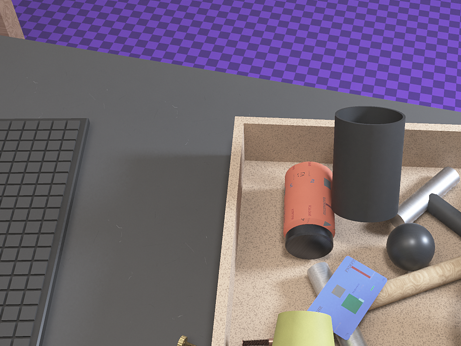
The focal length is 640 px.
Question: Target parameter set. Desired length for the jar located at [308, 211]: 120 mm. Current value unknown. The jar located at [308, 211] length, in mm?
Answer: 119 mm

